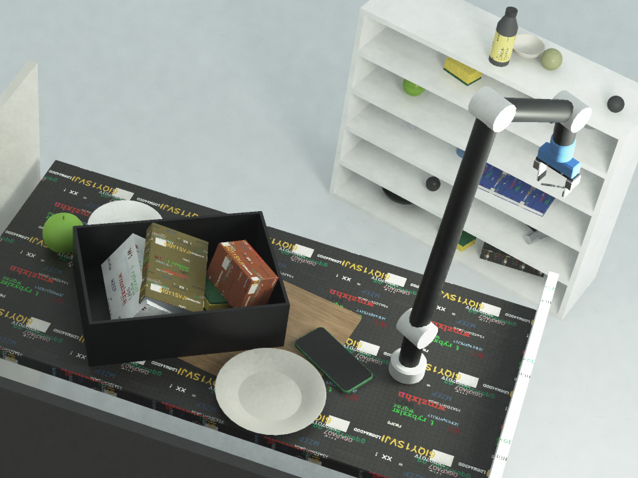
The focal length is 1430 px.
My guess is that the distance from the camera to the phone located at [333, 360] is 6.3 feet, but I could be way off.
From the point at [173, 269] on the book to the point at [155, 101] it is 5.9 feet.
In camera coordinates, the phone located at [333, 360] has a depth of 9.1 feet.
